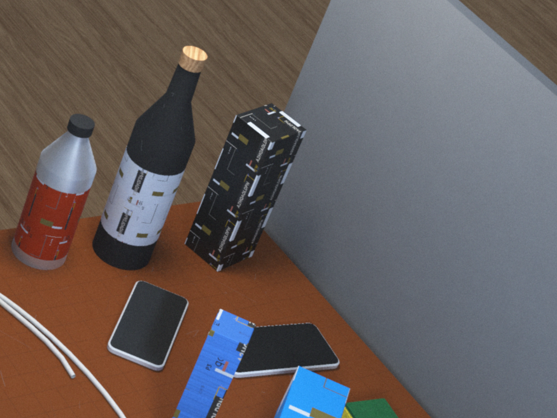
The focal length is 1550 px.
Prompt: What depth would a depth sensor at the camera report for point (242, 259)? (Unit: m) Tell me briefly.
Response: 2.03 meters from the camera.

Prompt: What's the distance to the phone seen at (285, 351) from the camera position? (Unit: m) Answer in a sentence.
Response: It's roughly 1.9 meters from the lens.

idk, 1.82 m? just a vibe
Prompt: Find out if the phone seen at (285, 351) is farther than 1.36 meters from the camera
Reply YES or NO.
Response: YES

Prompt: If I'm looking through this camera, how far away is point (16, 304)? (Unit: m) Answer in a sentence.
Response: It's 1.81 meters away.

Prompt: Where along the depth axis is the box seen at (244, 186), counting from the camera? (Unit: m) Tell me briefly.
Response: Close to 1.93 meters.

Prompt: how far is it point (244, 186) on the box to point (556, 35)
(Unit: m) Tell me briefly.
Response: roughly 2.87 meters

